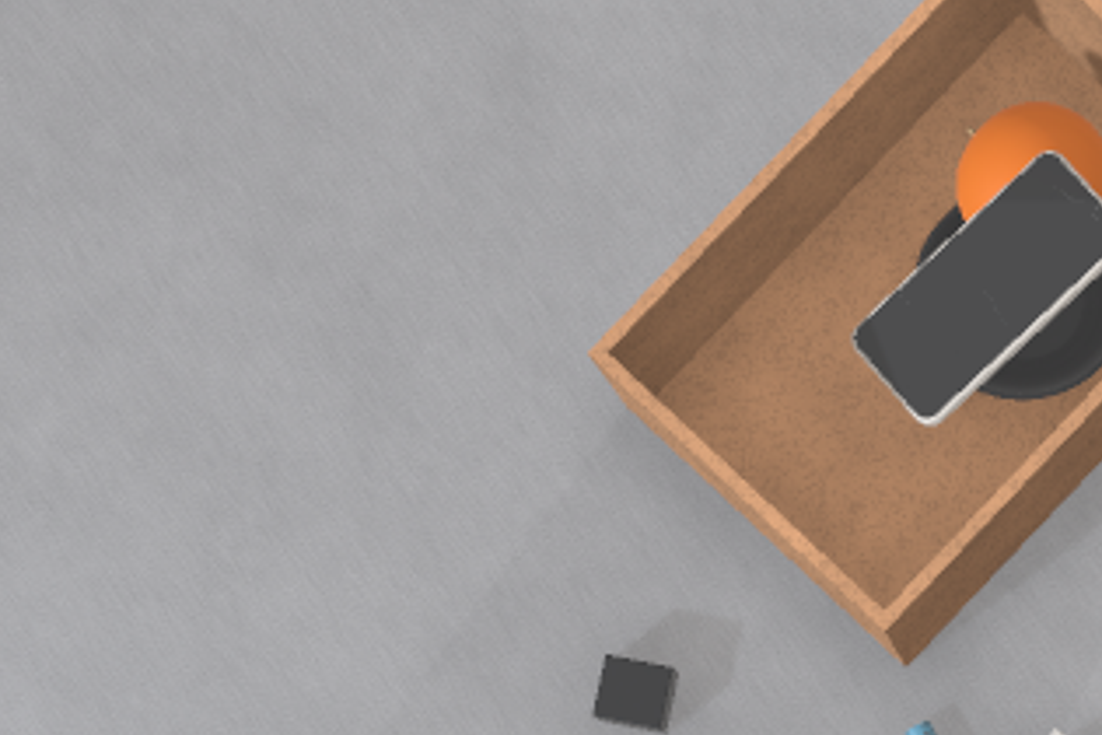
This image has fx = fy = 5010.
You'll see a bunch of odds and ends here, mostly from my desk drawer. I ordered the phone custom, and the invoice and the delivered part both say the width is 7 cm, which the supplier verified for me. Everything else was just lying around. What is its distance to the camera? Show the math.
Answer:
Physical span ≈ 7.0 cm (your figure)
Edge pixels: (948, 243), (1035, 335)
Span in the image = √((1035 - 948)² + (335 - 243)²) = 127 px
Distance = focal length · physical span / span in the image = 5010 · 7.0 / 127 = 276.1 cm
